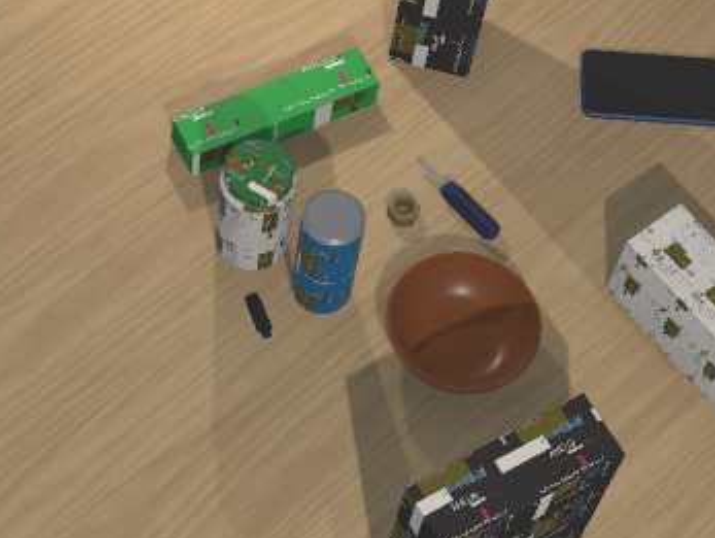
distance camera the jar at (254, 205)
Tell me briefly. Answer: Roughly 1.73 m.
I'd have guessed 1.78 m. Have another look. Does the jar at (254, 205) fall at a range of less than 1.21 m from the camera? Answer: No
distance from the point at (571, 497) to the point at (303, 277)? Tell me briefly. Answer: Around 0.33 m, point to point.
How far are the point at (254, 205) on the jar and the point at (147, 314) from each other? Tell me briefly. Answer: It's about 0.15 m.
